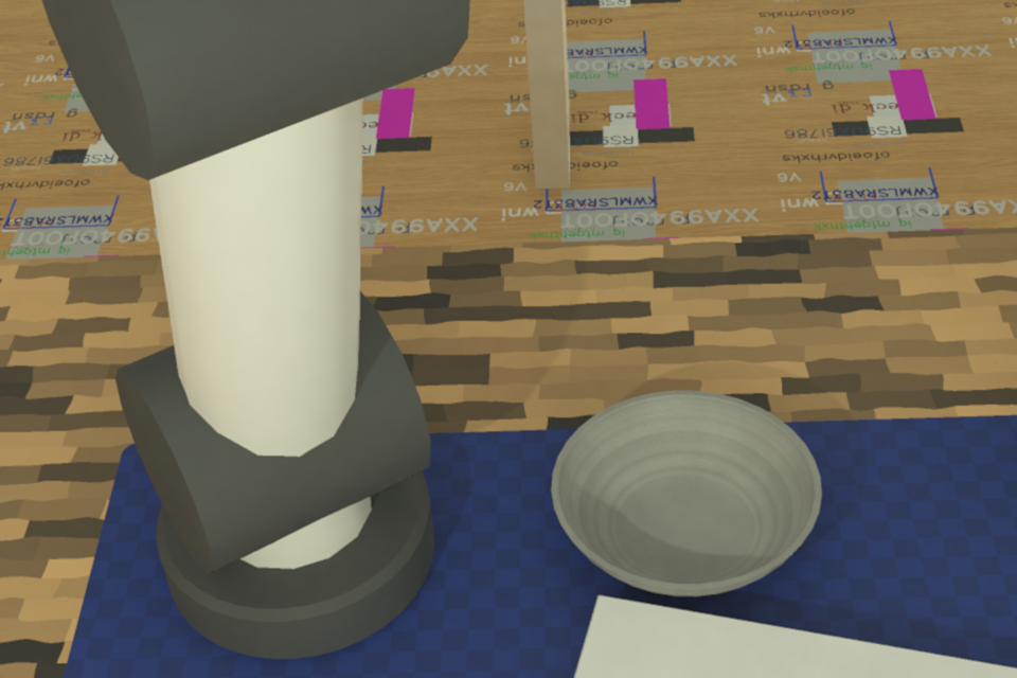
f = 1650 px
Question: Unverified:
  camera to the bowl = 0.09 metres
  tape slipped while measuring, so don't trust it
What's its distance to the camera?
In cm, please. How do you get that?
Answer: True size: about 12.4 cm
Edge pixels: (552, 493), (821, 493)
Size in the image = 821 - 552 = 269 px
Depth = focal length * true size / size in the image = 1650 * 12.4 / 269 = 76.1 cm
